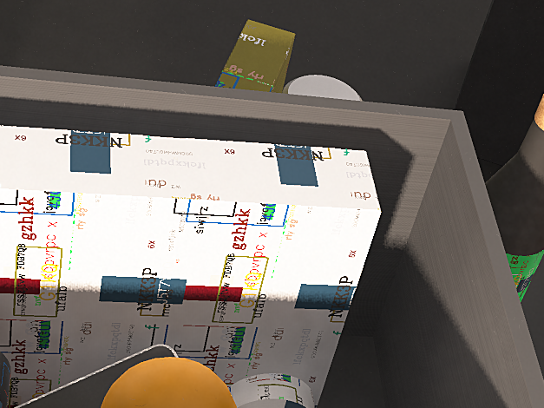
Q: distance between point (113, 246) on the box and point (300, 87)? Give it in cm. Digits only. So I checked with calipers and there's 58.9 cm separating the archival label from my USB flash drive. 29.6
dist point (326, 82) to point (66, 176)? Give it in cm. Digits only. 33.2
